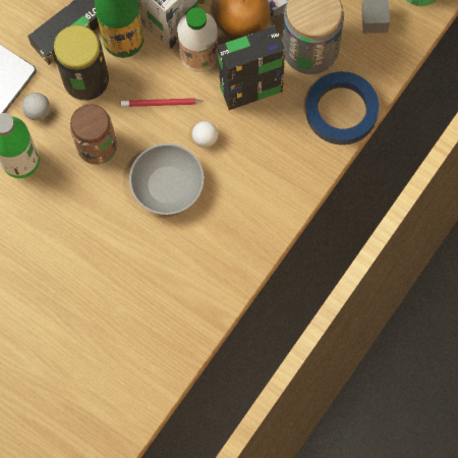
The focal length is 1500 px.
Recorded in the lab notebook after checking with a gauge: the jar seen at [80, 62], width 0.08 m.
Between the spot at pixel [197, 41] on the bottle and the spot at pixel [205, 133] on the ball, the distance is 0.17 m.
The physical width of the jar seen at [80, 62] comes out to 0.08 m.
